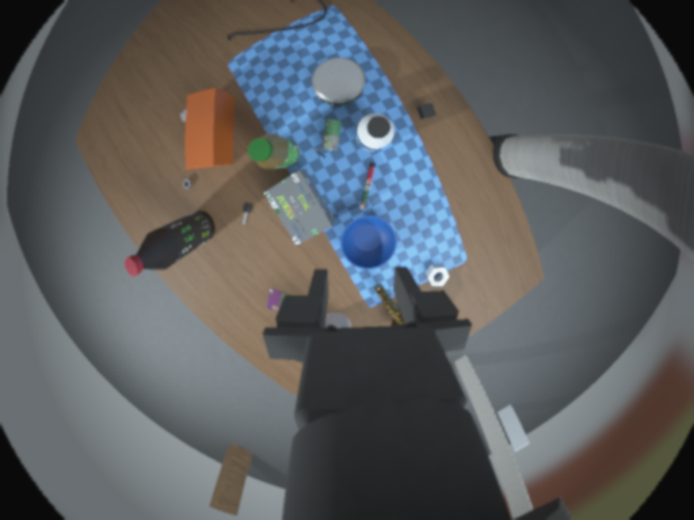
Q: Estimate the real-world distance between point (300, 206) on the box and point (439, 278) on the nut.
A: 0.306 meters.
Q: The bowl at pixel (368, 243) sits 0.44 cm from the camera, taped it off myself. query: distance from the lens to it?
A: 0.44 cm can't be right. It looks like about 0.438 meters.
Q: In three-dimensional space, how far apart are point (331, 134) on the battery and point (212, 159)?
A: 0.196 meters.
